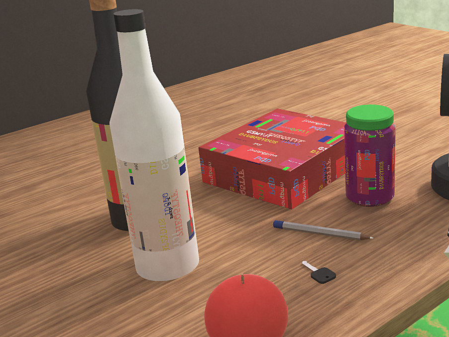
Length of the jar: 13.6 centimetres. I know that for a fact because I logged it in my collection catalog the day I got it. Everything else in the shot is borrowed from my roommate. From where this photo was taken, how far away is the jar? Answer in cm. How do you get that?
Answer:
True span: about 13.6 cm (from the question)
Edge pixels: (370, 104), (370, 206)
Apparent span = 206 - 104 = 102 px
Focal length: about 680 px
Distance from the camera = focal length * true span / apparent span = 680 * 13.6 / 102 = 90.7 cm
